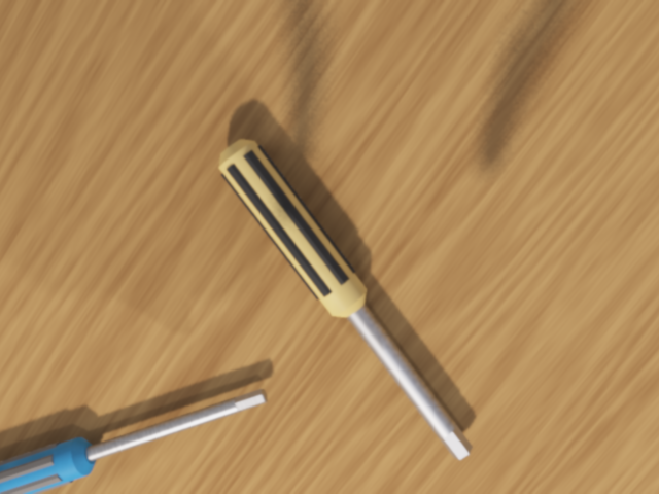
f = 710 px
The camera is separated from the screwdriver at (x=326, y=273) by 8.7 inches.
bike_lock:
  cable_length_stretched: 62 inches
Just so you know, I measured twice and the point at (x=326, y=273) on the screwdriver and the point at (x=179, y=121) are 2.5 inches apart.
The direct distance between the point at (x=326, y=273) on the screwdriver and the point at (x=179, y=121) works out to 2.5 inches.
